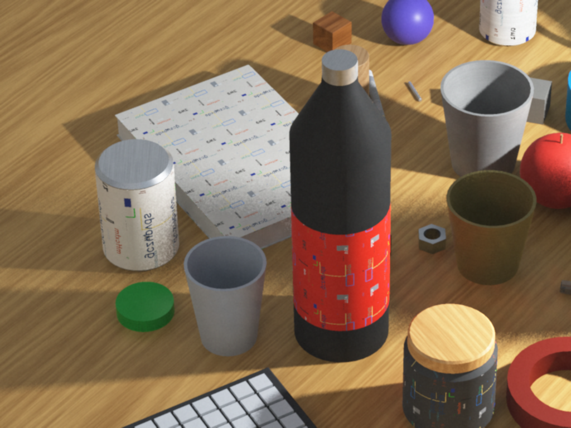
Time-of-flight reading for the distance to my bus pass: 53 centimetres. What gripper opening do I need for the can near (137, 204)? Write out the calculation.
Depth ≈ 204.4 cm
Edge pixels: (98, 208), (176, 202)
Size in the image = √((176 - 98)² + (208 - 202)²) = 78 px
Focal length ≈ 2160 px
Real size = depth · size in the image / focal length = 204.4 · 78 / 2160 = 7.4 cm
